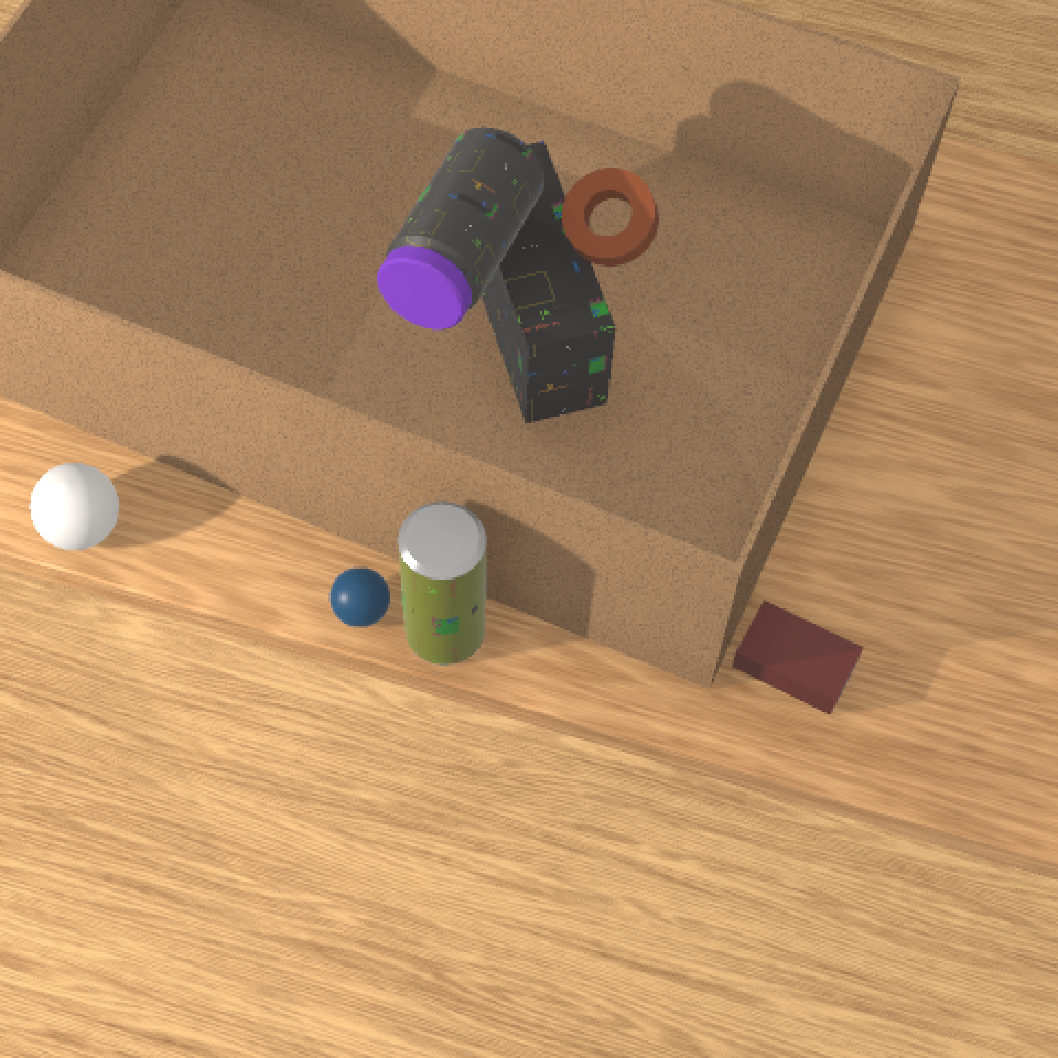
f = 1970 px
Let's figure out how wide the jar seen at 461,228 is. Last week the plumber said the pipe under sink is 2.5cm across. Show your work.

Depth ~ 125.4 cm
Endpoints: (417, 200), (503, 255)
Size in pixels = sqrt((503 - 417)**2 + (255 - 200)**2) = 102 px
Physical size = depth * size in pixels / focal length = 125.4 * 102 / 1970 = 6.5 cm
